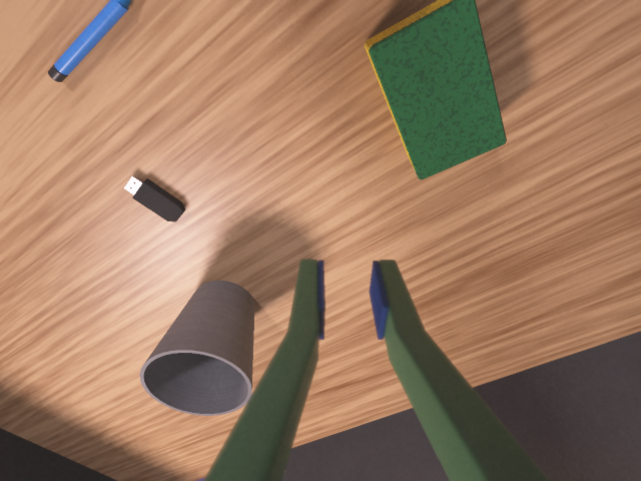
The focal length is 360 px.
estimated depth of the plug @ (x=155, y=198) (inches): 11.4
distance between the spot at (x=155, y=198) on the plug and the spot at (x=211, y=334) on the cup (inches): 4.6
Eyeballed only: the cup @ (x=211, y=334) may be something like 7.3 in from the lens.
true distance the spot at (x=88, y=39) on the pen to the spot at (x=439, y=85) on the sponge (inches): 8.6
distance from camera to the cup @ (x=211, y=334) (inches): 11.1
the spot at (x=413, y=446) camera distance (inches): 23.3
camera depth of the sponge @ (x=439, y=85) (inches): 8.3
